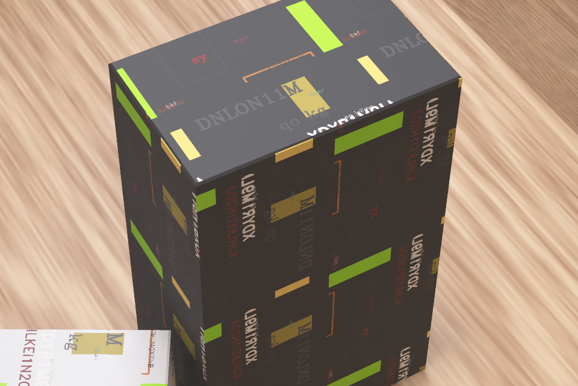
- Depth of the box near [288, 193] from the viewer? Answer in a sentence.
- The box near [288, 193] sits about 48.5cm away.
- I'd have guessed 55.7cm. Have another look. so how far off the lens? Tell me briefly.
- About 48.5cm.
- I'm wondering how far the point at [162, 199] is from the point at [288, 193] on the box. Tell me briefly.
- ~4.4cm
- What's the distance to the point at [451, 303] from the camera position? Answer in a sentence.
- It's about 63.7cm away.
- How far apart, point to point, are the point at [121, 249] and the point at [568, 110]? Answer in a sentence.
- I'd say 142.8cm.
